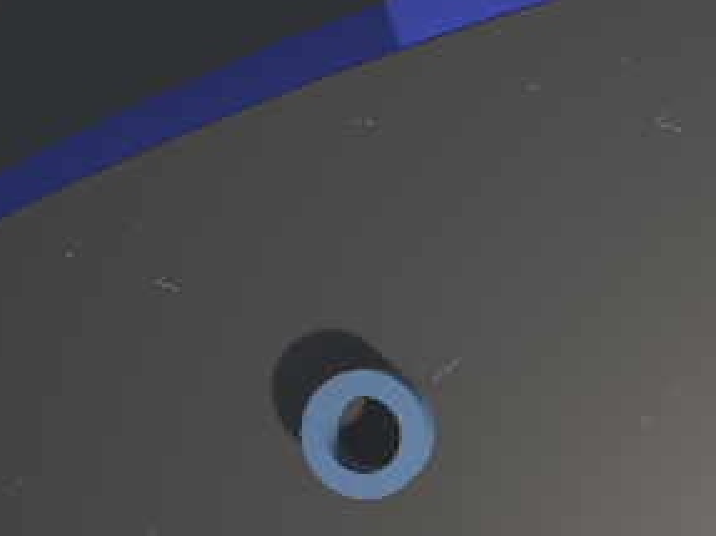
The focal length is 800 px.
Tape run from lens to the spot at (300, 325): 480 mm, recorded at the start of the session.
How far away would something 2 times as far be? 960 mm
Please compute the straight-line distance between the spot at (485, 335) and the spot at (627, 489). 120 mm
